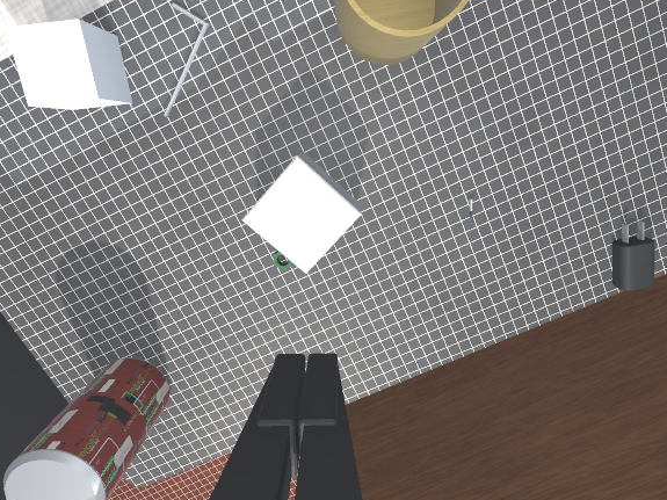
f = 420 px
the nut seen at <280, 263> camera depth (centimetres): 35.7
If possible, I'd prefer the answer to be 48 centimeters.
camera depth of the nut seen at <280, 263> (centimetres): 35.7
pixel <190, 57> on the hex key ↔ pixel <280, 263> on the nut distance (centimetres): 17.3
